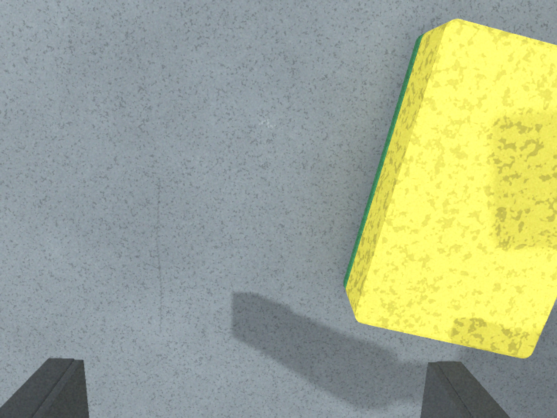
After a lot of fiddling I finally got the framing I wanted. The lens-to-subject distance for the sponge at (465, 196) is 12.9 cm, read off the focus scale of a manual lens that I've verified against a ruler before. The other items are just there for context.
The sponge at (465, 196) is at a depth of 12.9 cm.
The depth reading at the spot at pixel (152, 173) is 15.6 cm.
